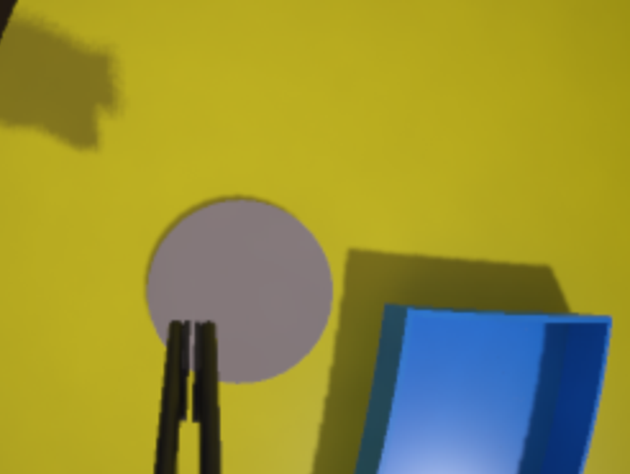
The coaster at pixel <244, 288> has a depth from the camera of 23 cm.
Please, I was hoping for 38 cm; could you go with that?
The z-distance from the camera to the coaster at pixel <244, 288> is 23 cm.
